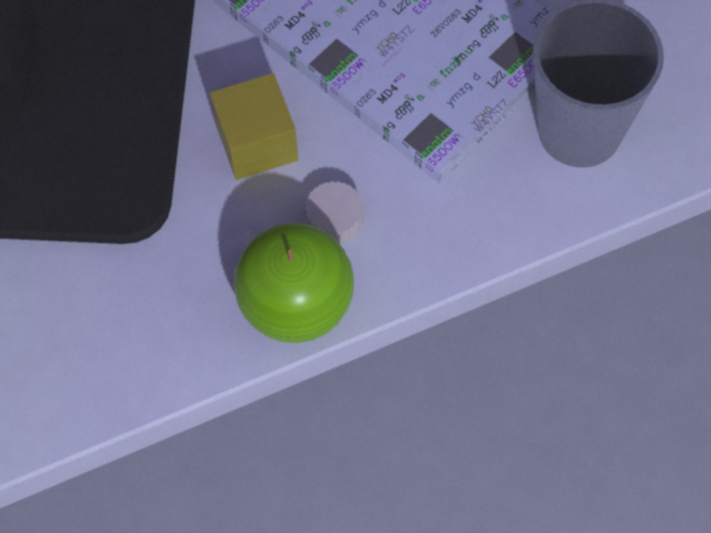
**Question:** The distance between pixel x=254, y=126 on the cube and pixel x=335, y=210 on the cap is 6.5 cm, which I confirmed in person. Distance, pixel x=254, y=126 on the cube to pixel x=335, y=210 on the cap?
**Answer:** 6.5 cm

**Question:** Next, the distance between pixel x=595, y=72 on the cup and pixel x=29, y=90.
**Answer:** 32.8 cm

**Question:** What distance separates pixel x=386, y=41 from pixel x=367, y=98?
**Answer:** 4 cm

